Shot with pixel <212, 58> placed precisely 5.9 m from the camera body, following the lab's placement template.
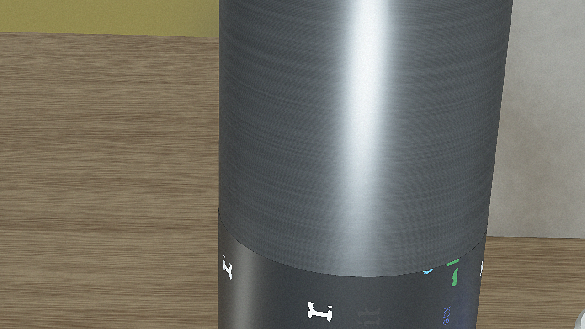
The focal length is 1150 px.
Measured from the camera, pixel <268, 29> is 0.375 m away.
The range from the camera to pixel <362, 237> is 0.393 m.
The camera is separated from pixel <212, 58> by 5.9 m.
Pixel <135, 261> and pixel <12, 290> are 0.433 m apart.
